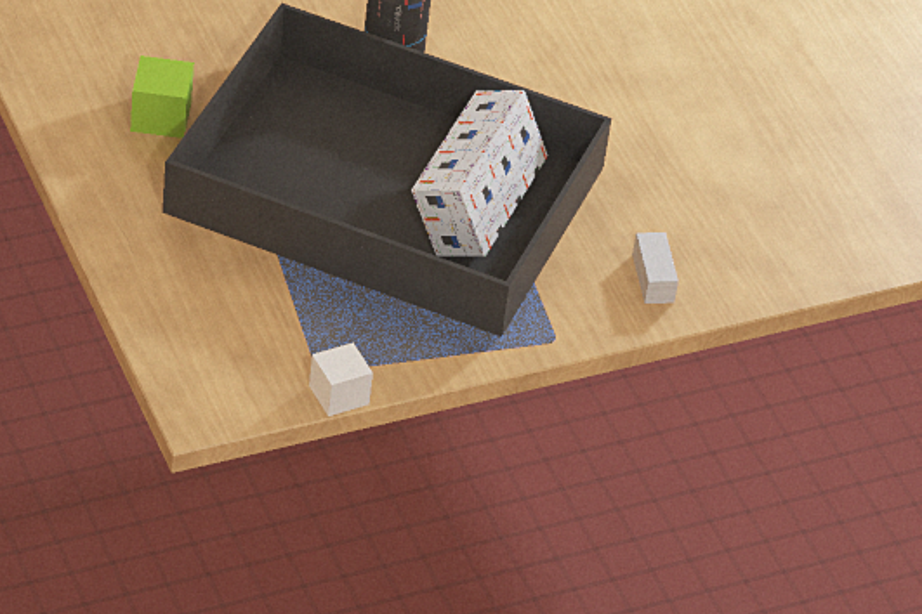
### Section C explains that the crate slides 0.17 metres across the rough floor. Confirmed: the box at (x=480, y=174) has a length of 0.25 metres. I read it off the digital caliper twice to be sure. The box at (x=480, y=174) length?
0.25 metres.

